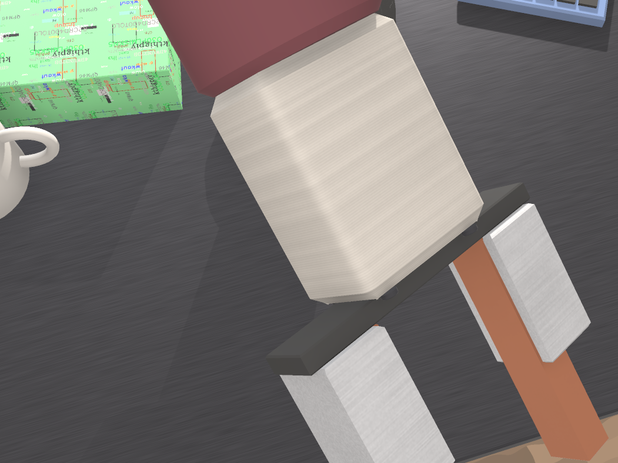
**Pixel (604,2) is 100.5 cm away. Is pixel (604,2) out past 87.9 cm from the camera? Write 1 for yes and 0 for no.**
1

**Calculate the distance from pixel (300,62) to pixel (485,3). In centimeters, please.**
80.3 cm

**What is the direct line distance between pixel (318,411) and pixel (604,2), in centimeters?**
85.9 cm

